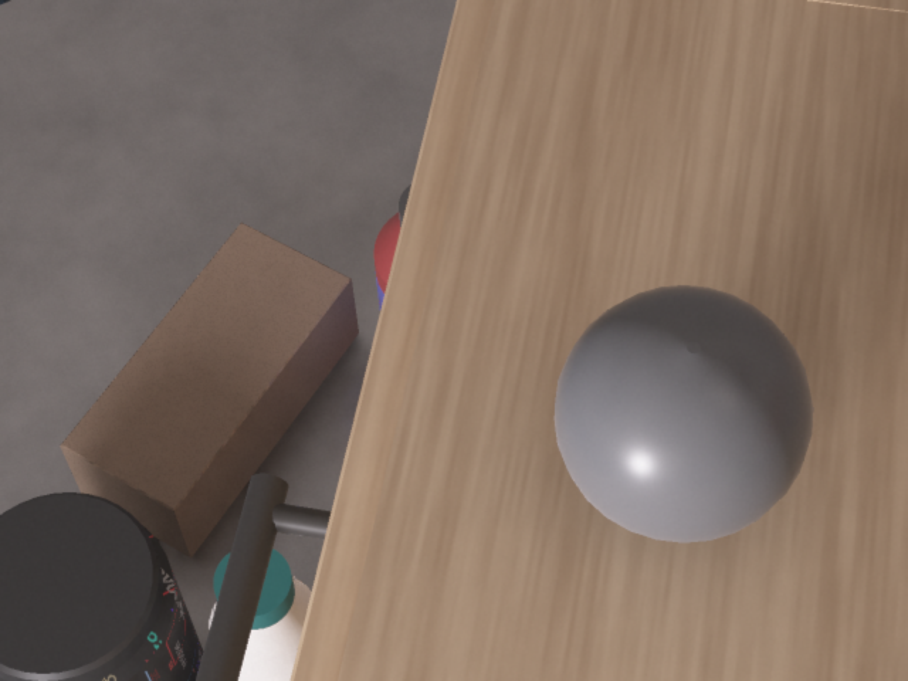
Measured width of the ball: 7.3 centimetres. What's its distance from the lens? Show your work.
Actual size = 7.3 cm (as stated)
Endpoints: (555, 414), (812, 414)
Size in pixels = 812 - 555 = 257 px
Focal length ≈ 1820 px
Distance = focal length · actual size / size in pixels = 1820 · 7.3 / 257 = 51.7 cm
